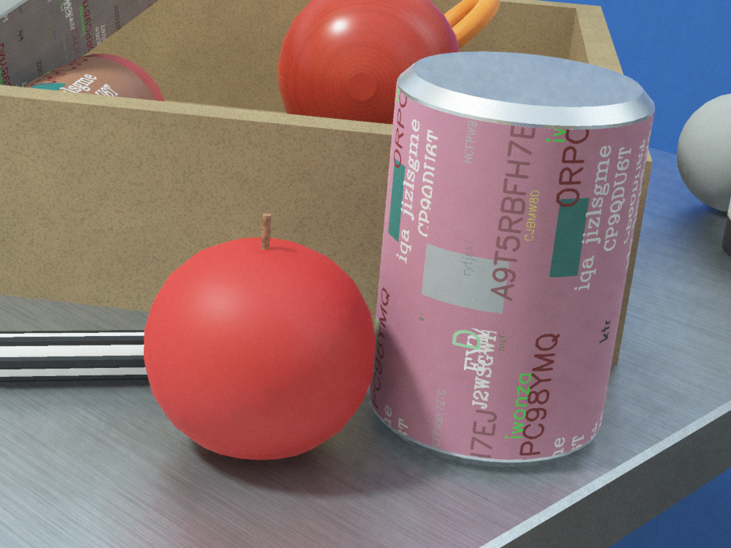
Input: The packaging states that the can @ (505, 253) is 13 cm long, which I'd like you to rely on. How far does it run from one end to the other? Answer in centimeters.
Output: 13
